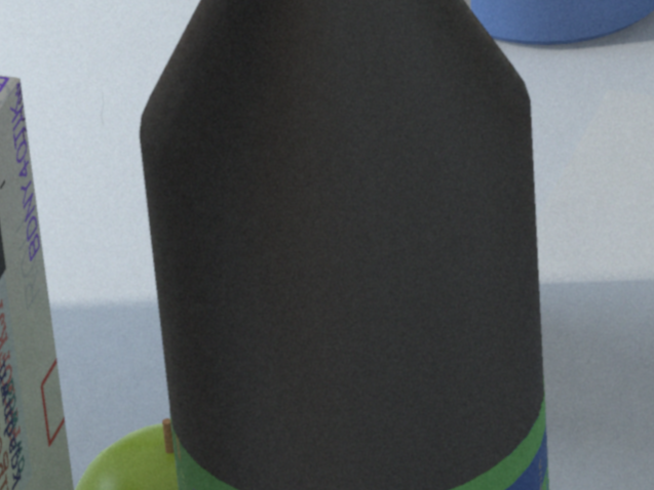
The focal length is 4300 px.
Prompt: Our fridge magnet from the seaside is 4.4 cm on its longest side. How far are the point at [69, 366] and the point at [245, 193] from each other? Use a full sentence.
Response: A straight line from the point at [69, 366] to the point at [245, 193] would be 36.3 cm long.

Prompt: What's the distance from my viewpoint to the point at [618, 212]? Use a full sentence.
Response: The point at [618, 212] has a depth from the camera of 133 cm.

